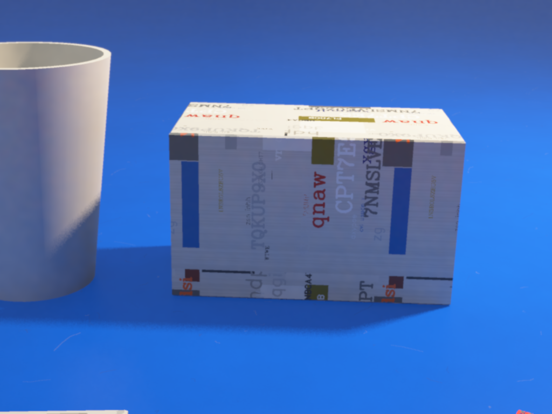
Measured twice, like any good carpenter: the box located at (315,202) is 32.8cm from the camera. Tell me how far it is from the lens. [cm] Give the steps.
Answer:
Distance ~ 32.8 cm (your figure)
Answer: 32.8 cm
